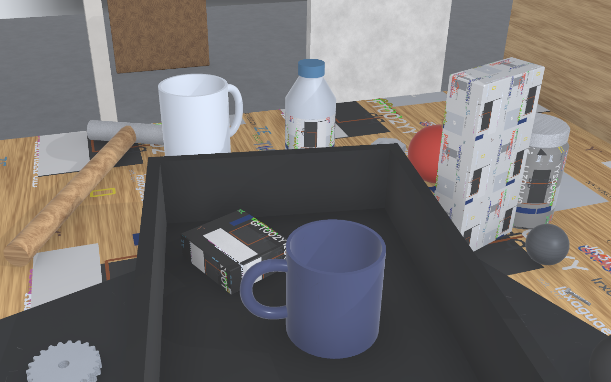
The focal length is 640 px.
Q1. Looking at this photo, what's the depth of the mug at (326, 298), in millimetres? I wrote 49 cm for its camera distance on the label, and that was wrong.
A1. around 469 millimeters

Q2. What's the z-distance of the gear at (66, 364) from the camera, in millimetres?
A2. around 484 millimeters

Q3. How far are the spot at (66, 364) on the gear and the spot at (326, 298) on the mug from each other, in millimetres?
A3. around 205 millimeters

